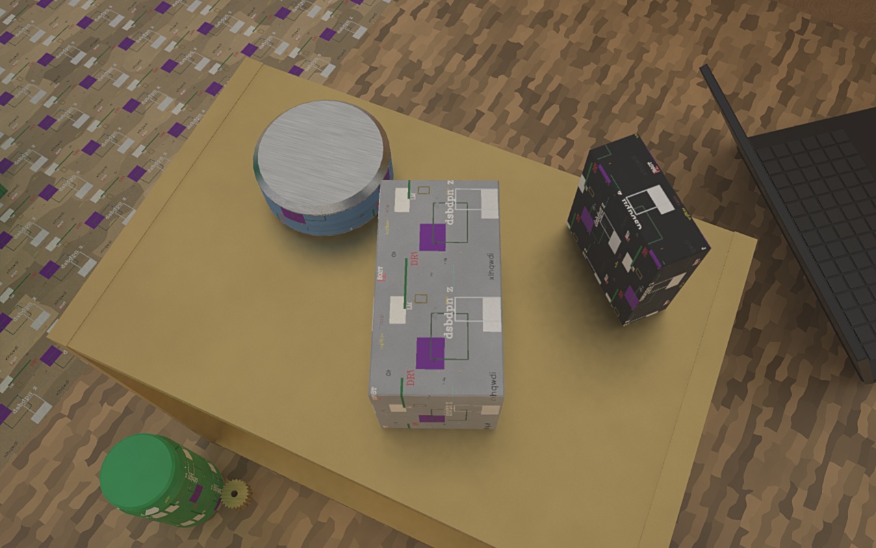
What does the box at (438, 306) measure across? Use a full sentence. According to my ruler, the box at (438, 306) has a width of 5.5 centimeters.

Edge to edge, the box at (438, 306) spans 5.5 centimeters.

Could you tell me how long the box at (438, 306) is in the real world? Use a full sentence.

Along its longest axis, the box at (438, 306) measures 11.6 centimeters.

